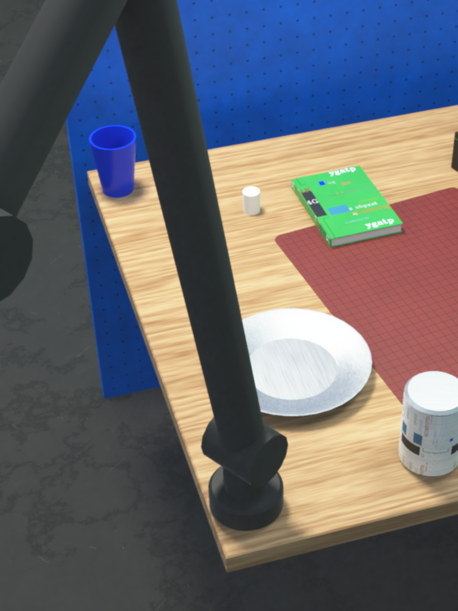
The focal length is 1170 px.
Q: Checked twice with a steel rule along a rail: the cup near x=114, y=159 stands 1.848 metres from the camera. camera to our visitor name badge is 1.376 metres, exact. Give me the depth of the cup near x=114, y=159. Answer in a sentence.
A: Seen from the camera, the cup near x=114, y=159 lies at a depth of 1.848 metres.
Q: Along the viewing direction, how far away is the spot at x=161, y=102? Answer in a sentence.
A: The spot at x=161, y=102 is at a depth of 0.947 metres.
